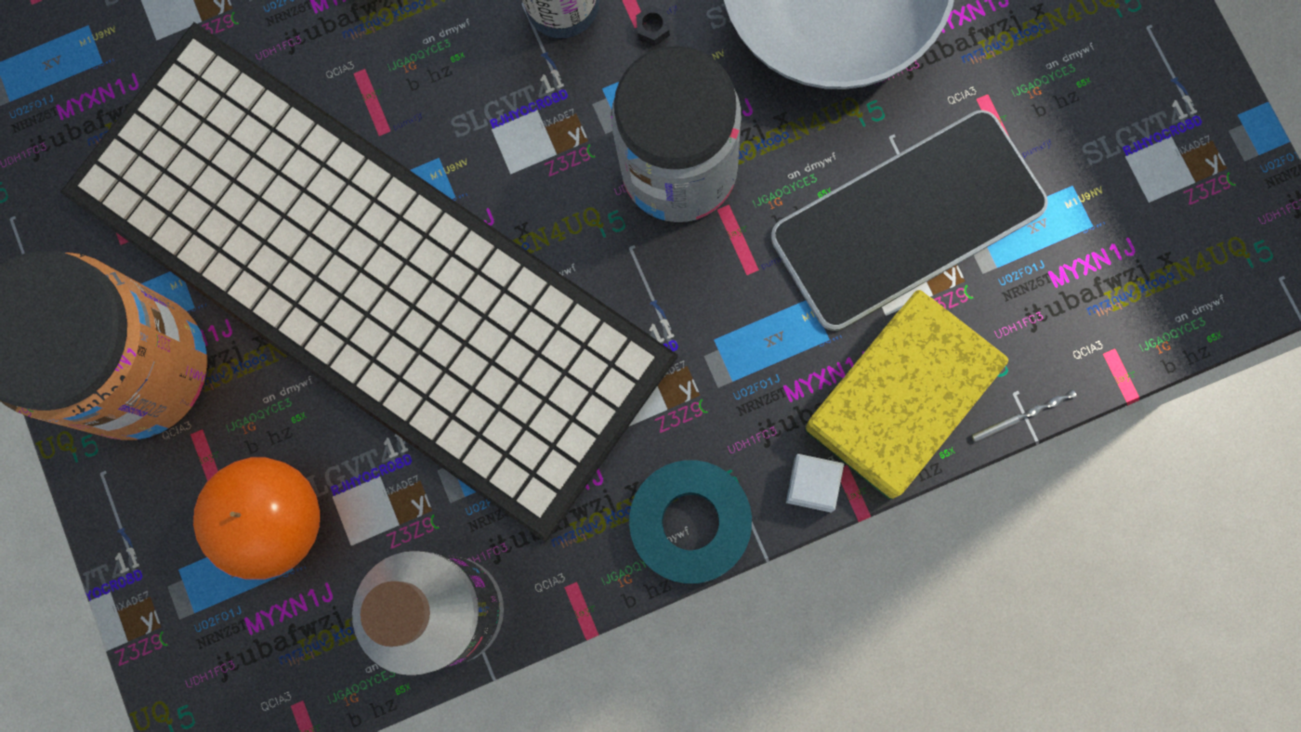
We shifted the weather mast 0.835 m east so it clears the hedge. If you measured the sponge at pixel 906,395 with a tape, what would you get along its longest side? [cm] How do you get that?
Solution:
Distance ≈ 75.3 cm
Edge pixels: (848, 466), (963, 323)
Size in the image = √((963 - 848)² + (466 - 323)²) = 184 px
Focal length ≈ 1370 px
True size = distance · size in the image / focal length = 75.3 · 184 / 1370 = 10.1 cm
